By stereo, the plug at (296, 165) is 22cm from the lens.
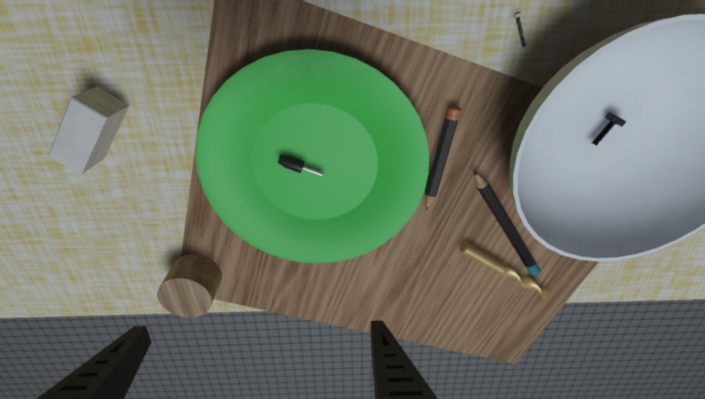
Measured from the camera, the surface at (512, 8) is 19.1cm away.
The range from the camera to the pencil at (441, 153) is 22.1cm.
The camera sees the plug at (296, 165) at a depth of 22cm.
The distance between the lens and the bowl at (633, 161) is 23cm.
